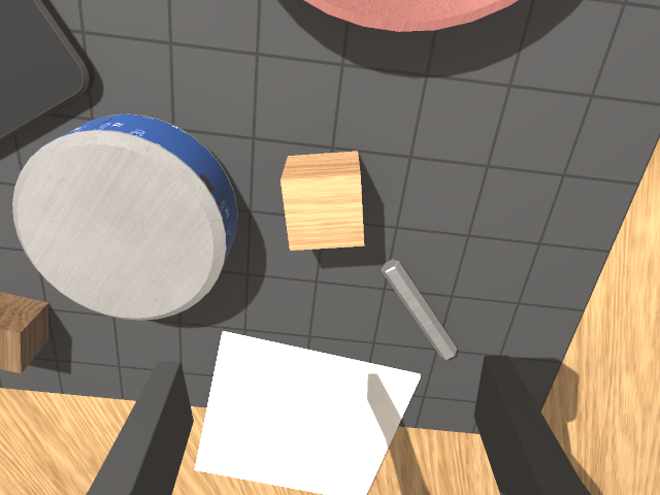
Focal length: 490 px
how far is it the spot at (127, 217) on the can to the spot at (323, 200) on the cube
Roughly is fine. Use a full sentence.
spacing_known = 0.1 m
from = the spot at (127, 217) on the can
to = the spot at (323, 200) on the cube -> Taking depth into account, the spot at (127, 217) on the can and the spot at (323, 200) on the cube are 0.1 m apart.
